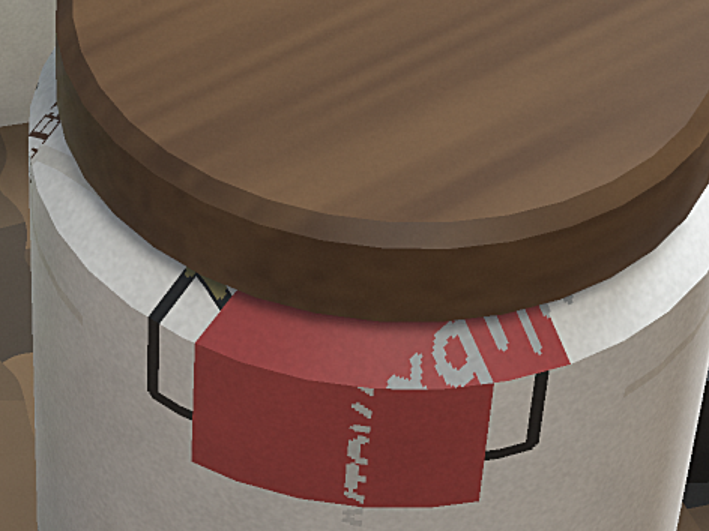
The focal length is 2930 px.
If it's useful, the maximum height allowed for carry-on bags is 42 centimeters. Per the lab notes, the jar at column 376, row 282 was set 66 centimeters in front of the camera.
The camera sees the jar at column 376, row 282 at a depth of 66 centimeters.
